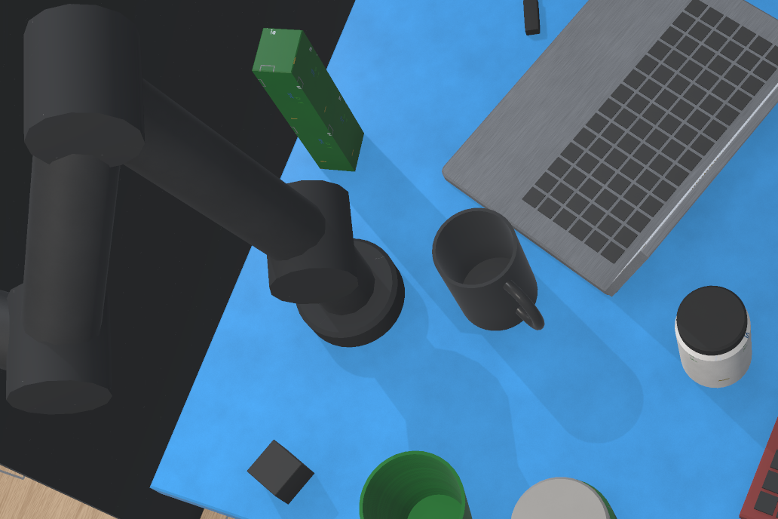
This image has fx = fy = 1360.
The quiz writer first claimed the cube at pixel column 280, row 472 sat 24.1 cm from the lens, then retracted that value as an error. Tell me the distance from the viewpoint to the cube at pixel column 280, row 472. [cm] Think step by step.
Physical size ≈ 4.8 cm
Opposite edges: (260, 455), (300, 489)
Size in pixels = √((300 - 260)² + (489 - 455)²) = 52 px
Distance from the camera = focal length × physical size / size in pixels = 1360 × 4.8 / 52 = 125.5 cm
